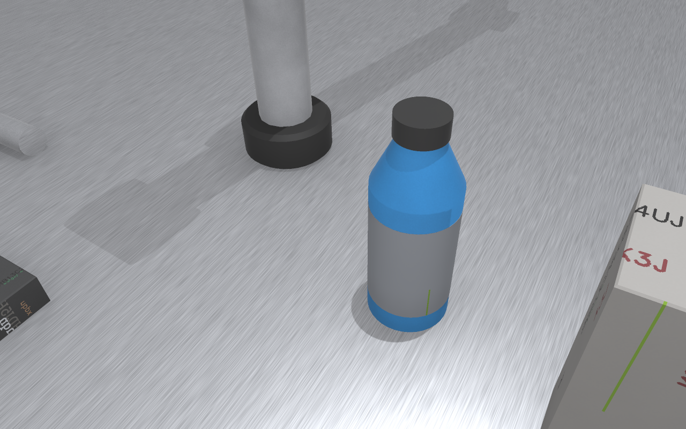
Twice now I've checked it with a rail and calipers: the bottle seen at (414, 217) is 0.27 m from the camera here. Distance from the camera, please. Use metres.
0.27 metres
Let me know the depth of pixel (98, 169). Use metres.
0.462 metres
